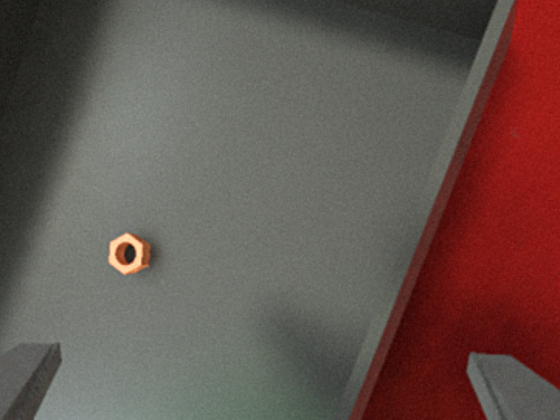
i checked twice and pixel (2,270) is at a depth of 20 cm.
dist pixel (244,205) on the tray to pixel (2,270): 8 cm
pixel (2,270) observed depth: 20 cm
